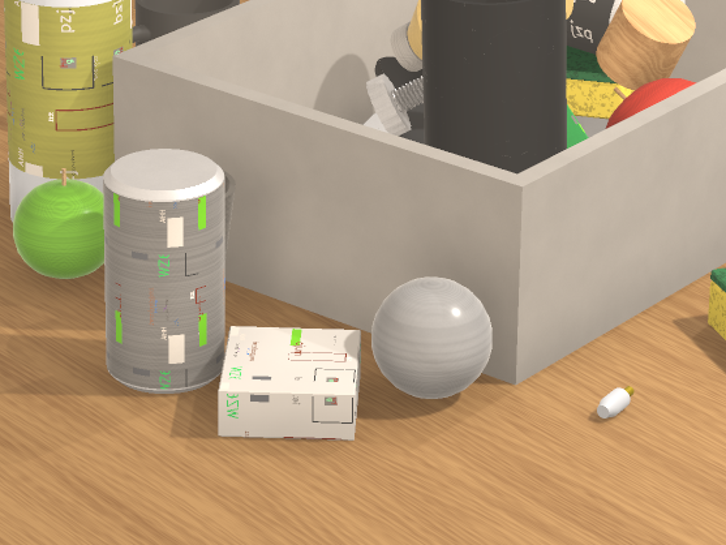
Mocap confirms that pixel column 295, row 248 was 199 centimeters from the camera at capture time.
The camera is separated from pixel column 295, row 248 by 199 centimeters.
